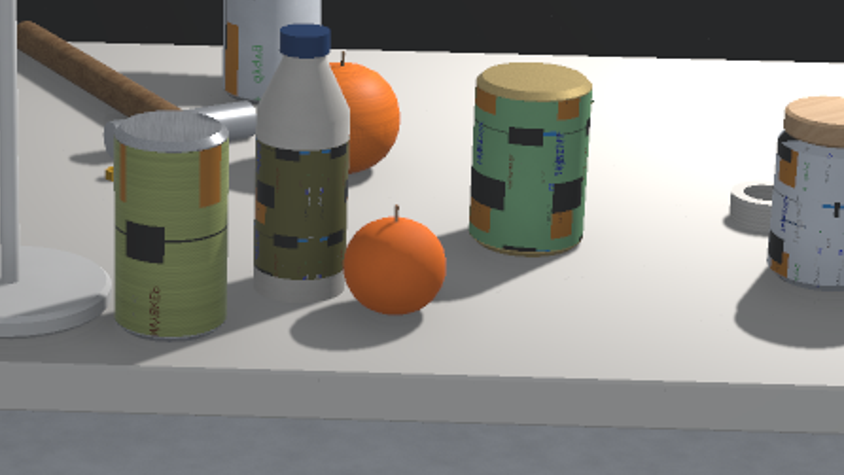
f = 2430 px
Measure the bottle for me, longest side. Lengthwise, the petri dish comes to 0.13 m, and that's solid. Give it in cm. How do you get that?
Depth ≈ 144.9 cm
Edges: (299, 302), (305, 24)
Apparent span = √((305 - 299)² + (302 - 24)²) = 278 px
Actual span = depth · apparent span / focal length = 144.9 · 278 / 2430 = 16.6 cm
